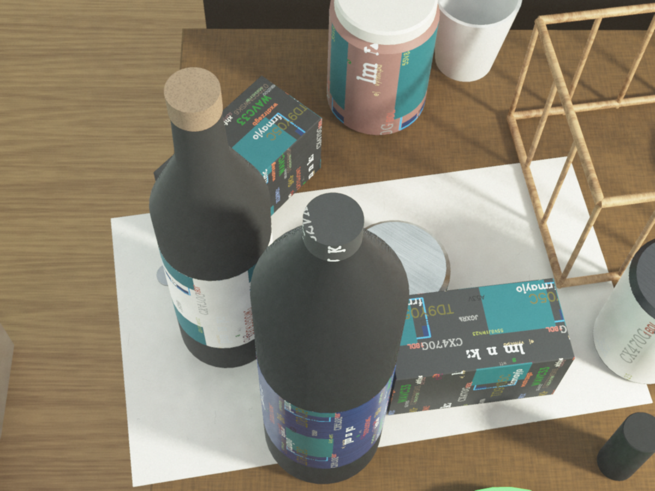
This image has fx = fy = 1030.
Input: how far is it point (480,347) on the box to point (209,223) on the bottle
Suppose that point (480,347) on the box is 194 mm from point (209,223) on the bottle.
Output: 194 mm
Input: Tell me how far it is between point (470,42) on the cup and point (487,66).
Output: 46 mm
